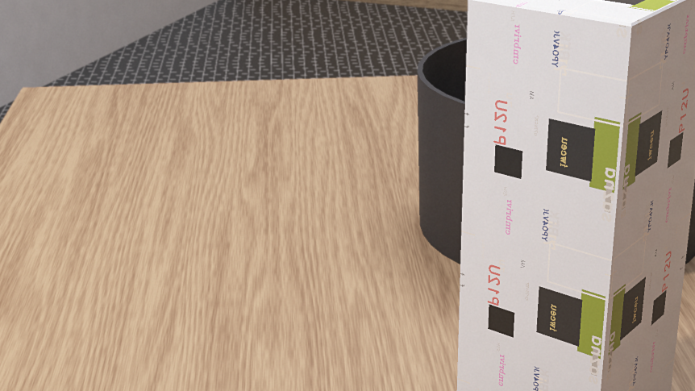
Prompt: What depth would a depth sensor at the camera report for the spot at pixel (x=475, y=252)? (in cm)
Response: About 49.1 cm

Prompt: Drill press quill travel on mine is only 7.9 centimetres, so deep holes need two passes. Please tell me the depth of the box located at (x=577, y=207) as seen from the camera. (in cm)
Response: About 45.3 cm

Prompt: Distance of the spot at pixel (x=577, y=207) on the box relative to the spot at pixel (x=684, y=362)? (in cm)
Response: About 16.3 cm

